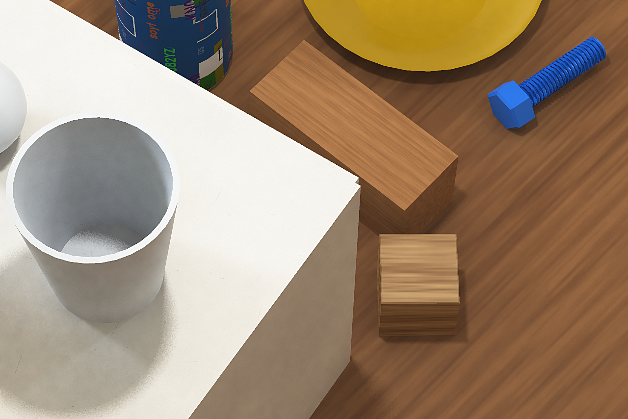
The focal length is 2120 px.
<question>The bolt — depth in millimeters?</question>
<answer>1237</answer>
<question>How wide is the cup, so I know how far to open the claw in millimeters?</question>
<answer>71</answer>
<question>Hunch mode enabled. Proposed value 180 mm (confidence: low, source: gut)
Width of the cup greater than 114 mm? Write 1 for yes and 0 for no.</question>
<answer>0</answer>
